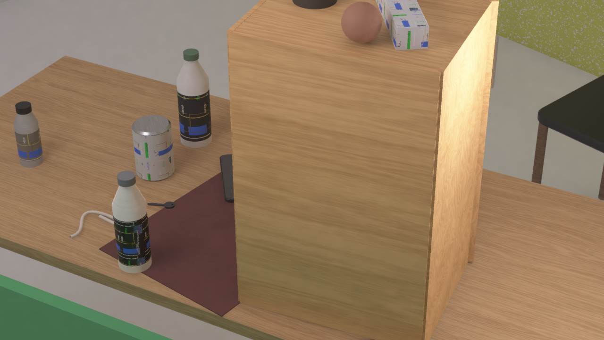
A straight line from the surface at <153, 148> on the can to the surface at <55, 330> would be 0.7 metres long.
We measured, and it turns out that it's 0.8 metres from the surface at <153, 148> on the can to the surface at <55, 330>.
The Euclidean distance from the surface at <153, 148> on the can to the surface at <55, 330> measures 0.8 metres.
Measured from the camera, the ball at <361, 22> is 1.9 metres away.
